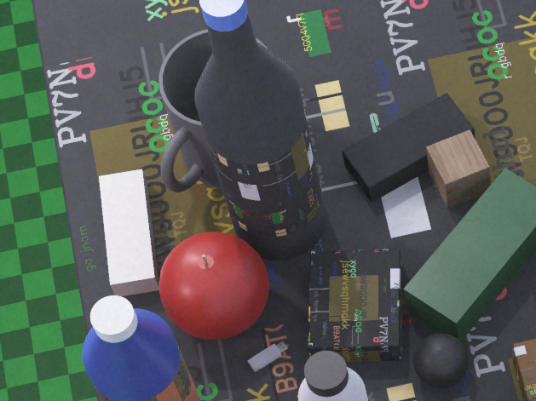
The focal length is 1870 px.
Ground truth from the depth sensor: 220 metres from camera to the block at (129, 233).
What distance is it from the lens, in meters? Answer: About 1.49 metres, going by the photo. Is 220 metres a typo?
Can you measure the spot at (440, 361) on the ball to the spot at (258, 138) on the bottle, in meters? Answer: about 0.22 metres
